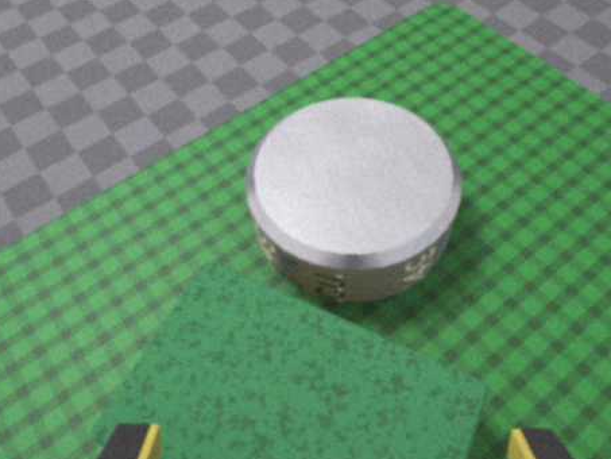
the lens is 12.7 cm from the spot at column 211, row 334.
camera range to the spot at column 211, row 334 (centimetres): 12.7
